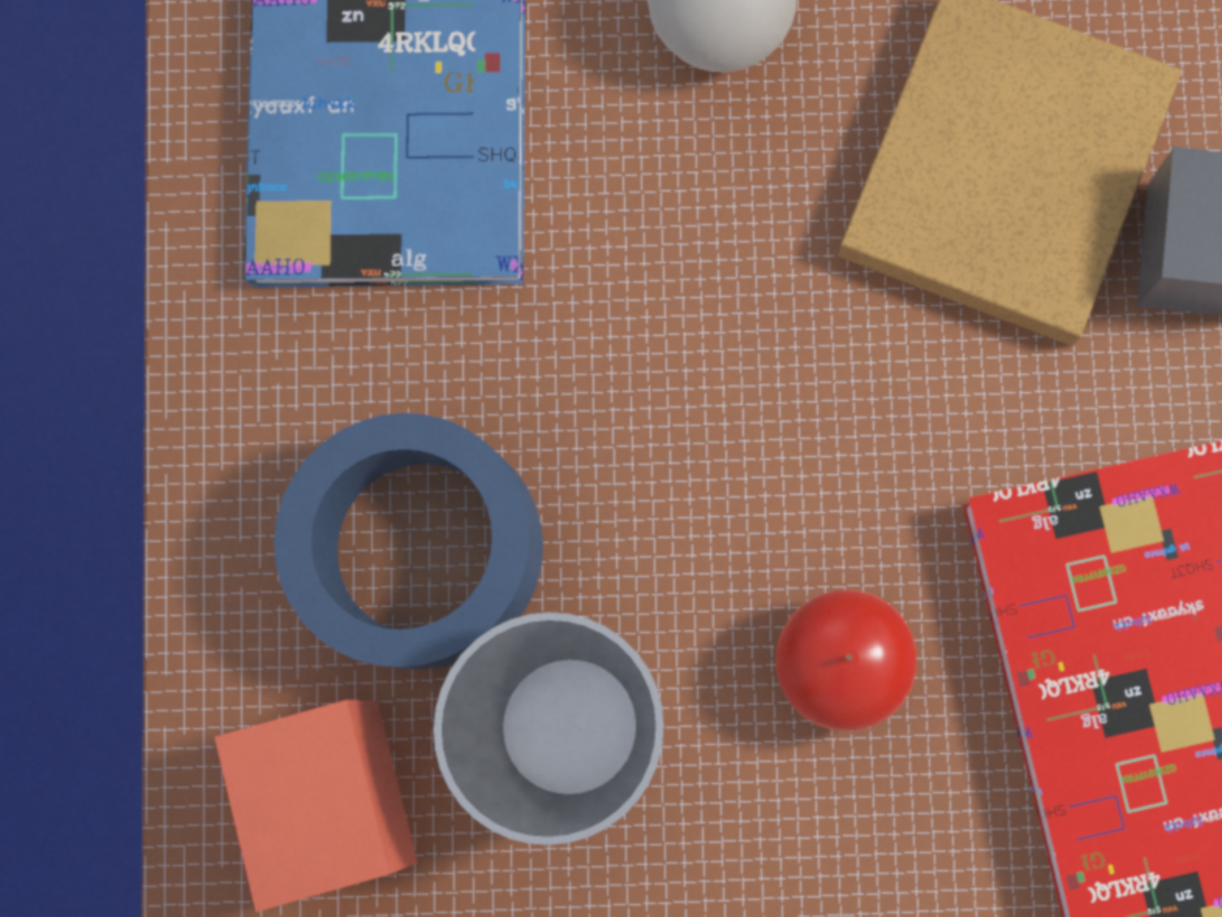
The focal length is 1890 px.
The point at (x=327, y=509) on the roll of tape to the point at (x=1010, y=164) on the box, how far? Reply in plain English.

About 335 millimetres apart.

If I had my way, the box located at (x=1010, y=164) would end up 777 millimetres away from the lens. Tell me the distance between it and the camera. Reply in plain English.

It's about 839 millimetres away.

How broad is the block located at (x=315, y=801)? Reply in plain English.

About 70 millimetres.

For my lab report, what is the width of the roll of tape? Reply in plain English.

About 108 millimetres.

